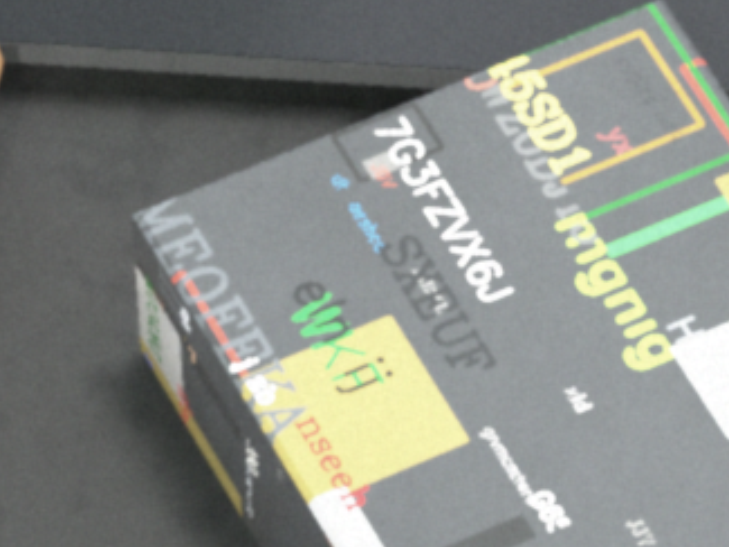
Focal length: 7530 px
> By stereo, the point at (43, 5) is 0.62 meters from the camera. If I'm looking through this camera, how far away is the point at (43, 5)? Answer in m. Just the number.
0.62
